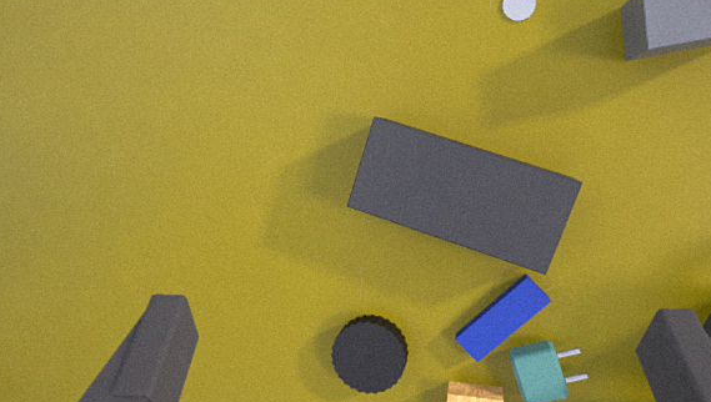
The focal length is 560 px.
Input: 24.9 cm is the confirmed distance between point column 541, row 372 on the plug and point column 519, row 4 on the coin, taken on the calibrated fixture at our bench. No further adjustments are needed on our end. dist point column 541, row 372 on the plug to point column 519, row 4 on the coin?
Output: 24.9 cm
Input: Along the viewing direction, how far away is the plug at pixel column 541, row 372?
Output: 37.6 cm
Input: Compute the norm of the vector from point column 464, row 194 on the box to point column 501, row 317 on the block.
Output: 9.9 cm
